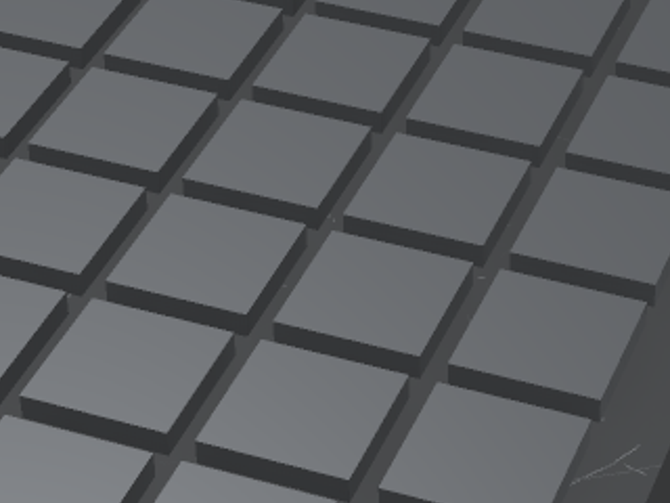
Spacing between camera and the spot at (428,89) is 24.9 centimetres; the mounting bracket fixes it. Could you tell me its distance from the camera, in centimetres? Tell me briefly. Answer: From what you told me, 24.9 cm.
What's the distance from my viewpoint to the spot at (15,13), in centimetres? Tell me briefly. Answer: It's 26.2 cm away.
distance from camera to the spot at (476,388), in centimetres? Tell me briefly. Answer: The camera is 21.7 cm from the spot at (476,388).
